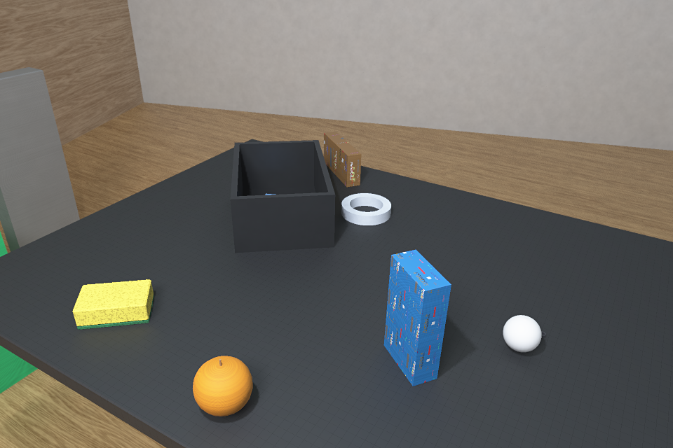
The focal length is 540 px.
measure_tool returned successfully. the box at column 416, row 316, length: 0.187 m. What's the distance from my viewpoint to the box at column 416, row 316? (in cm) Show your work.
True size = 18.7 cm (your figure)
Edge pixels: (411, 384), (422, 256)
Size in pixels = sqrt((422 - 411)^2 + (384 - 256)^2) = 128 px
Distance from the camera = focal length * true size / size in pixels = 540 * 18.7 / 128 = 78.9 cm
